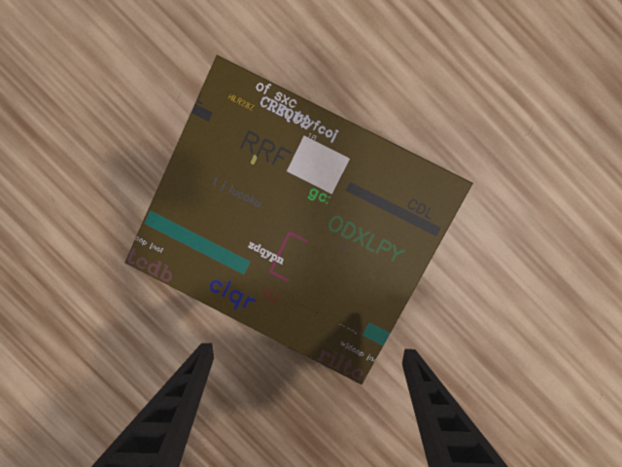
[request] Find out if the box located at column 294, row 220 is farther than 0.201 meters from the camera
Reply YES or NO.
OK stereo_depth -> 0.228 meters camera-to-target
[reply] YES
